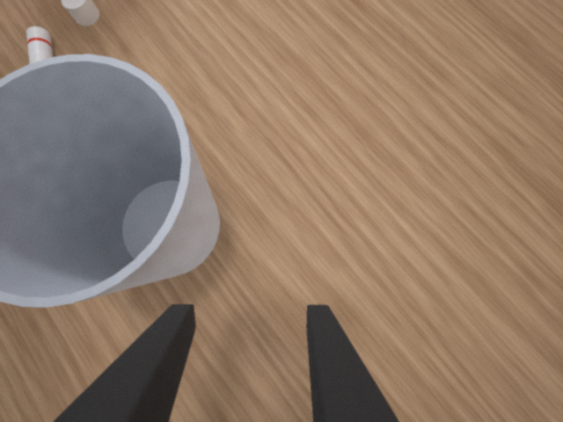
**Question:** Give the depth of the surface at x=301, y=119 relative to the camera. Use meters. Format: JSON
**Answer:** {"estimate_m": 0.234}

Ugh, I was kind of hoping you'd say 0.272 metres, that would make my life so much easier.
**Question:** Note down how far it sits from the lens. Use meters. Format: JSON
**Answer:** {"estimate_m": 0.234}

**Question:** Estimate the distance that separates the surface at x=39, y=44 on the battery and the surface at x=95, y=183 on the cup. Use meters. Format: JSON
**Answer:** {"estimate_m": 0.133}

